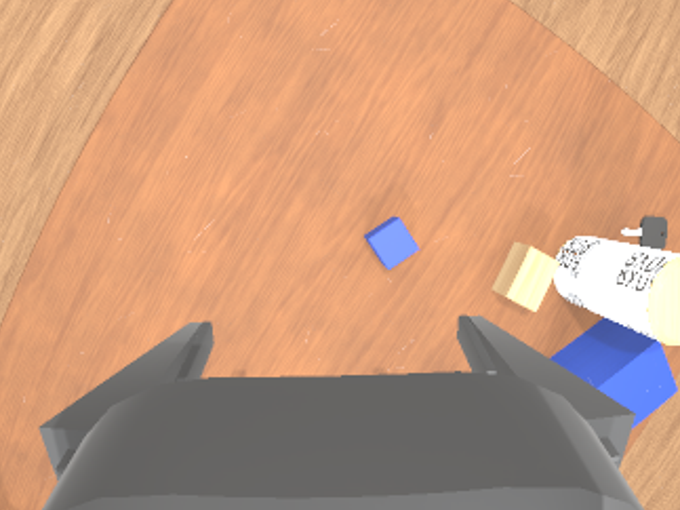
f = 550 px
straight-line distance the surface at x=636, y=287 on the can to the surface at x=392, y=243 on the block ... 0.16 meters
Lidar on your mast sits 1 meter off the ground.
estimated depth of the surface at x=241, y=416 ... 0.055 meters
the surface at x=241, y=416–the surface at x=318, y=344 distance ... 0.342 meters
